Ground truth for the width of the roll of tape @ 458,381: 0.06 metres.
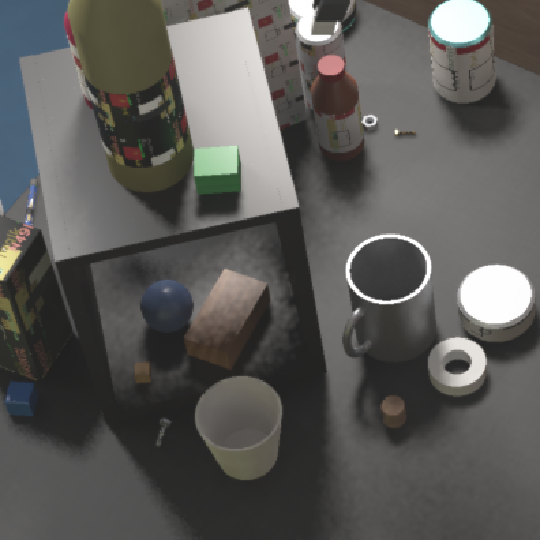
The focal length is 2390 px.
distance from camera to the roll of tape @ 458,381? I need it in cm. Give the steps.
Real size ≈ 6.0 cm (your figure)
Endpoints: (428, 366), (486, 366)
Apparent size = 486 - 428 = 58 px
Distance from the camera = focal length × real size / apparent size = 2390 × 6.0 / 58 = 247.2 cm
